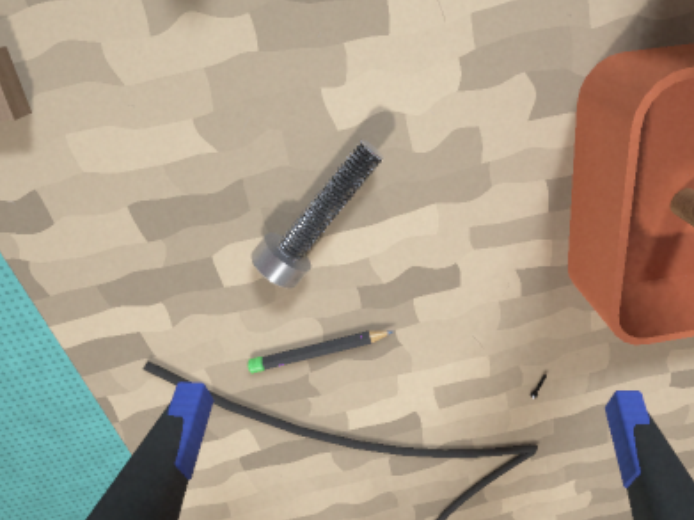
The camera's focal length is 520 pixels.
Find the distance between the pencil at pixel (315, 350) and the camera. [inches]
Around 13.2 inches.
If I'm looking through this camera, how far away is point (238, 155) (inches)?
Roughly 11.3 inches from the viewpoint.
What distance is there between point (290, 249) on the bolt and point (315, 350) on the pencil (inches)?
~3.1 inches
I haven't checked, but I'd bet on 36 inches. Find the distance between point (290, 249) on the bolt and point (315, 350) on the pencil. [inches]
Roughly 3.1 inches.
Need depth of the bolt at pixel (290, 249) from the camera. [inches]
11.3 inches from the camera.
